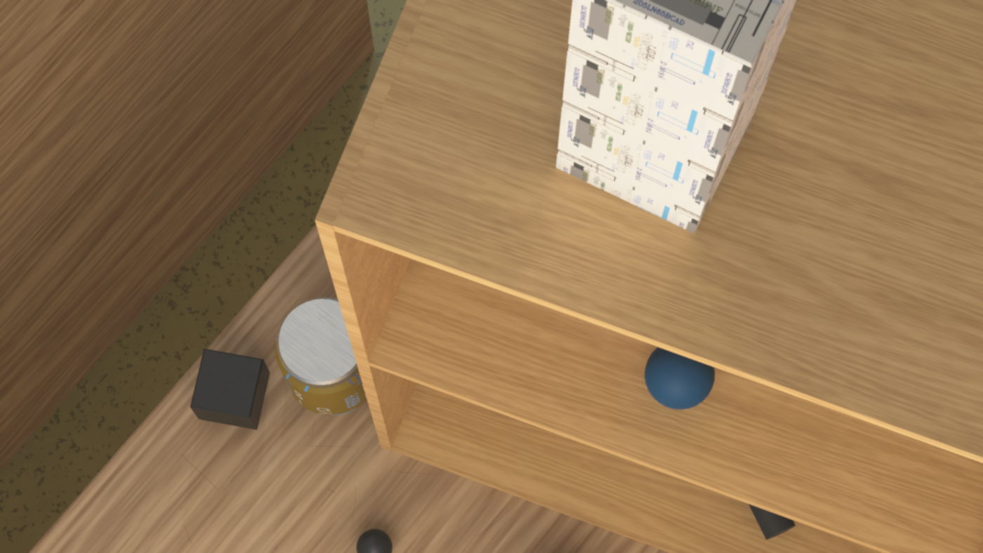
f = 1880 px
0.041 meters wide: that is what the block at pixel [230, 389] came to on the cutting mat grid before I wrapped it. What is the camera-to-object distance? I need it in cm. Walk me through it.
Physical size ≈ 4.1 cm (given)
Opposite edges: (195, 382), (264, 395)
Apparent size = √((264 − 195)² + (395 − 382)²) = 70 px
Depth = focal length × physical size / apparent size = 1880 × 4.1 / 70 = 110.1 cm
